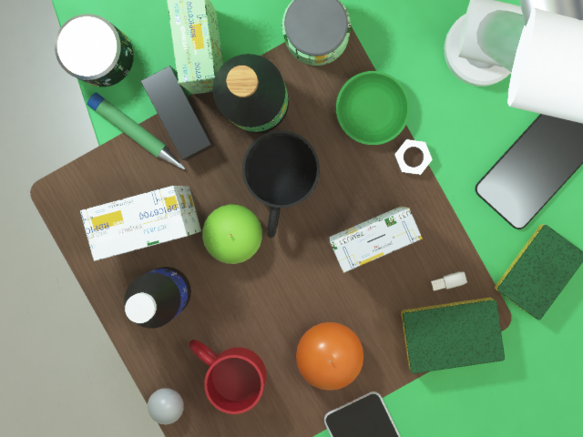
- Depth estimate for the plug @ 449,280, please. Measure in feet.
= 5.2
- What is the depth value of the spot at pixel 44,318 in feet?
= 7.7
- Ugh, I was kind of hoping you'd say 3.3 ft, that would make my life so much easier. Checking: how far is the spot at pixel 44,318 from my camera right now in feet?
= 7.7
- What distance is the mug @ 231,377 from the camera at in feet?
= 5.3
